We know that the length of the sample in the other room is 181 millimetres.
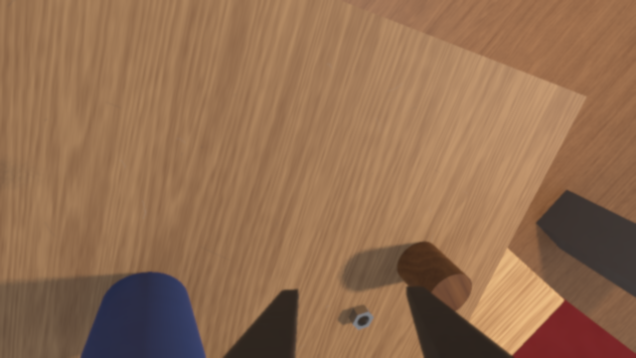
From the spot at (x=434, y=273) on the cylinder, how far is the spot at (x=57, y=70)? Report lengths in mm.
254 millimetres.

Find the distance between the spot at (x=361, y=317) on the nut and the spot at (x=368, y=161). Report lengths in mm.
138 millimetres.

